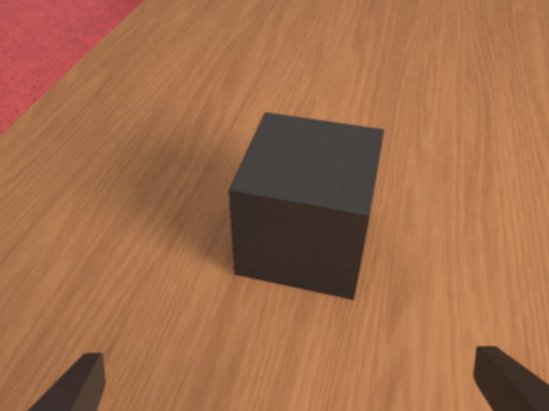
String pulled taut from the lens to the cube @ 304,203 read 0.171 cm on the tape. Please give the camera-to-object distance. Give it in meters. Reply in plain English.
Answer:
Roughly 0.171 m. The 0.171 cm figure must have the wrong number or unit.
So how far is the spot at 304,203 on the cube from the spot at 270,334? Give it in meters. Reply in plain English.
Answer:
I'd say 0.05 m.
